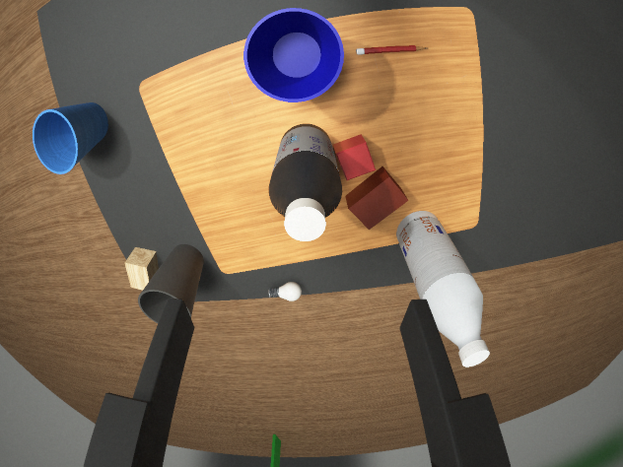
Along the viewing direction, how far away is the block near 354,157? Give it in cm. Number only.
32.5
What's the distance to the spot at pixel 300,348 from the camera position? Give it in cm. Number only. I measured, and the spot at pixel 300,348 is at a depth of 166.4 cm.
166.4
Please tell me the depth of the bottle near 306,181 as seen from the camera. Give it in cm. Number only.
22.8
